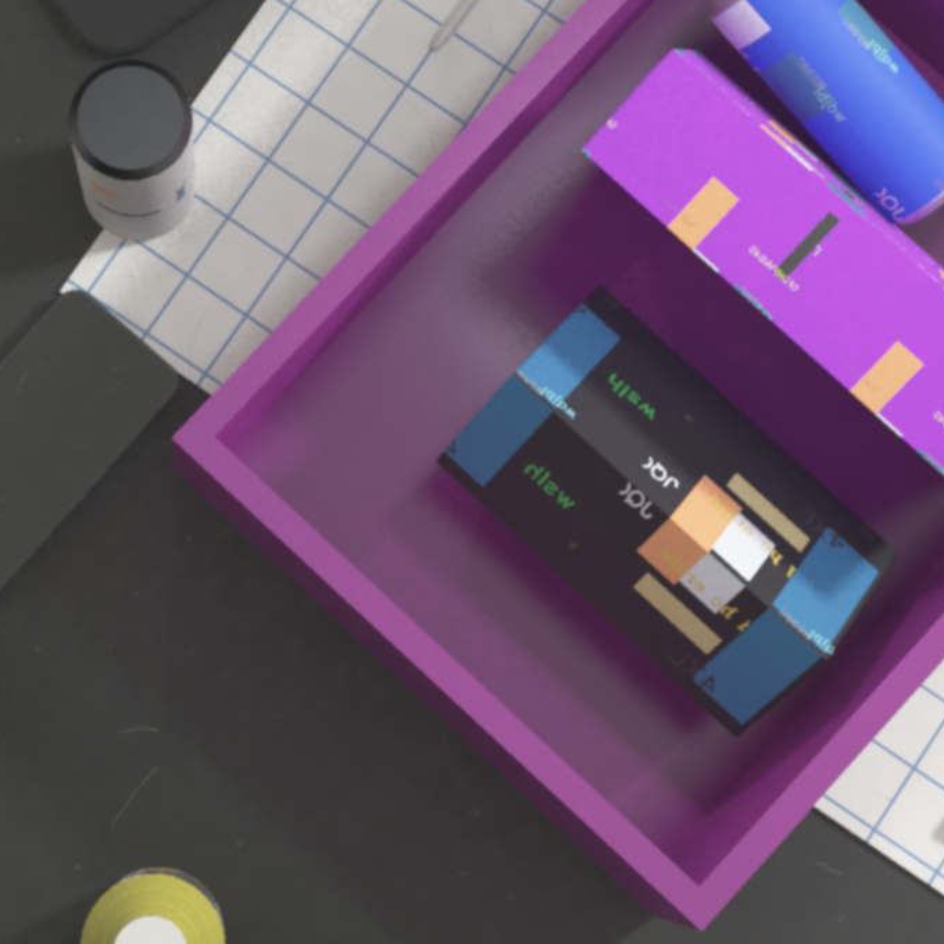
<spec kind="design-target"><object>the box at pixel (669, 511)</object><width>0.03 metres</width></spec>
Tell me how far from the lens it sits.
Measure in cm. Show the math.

Real size ~ 11.1 cm
Endpoints: (591, 602), (755, 423)
Size in the image = sqrt((755 - 591)**2 + (602 - 423)**2) = 243 px
Focal length ~ 2680 px
Depth = focal length * real size / size in the image = 2680 * 11.1 / 243 = 122.4 cm
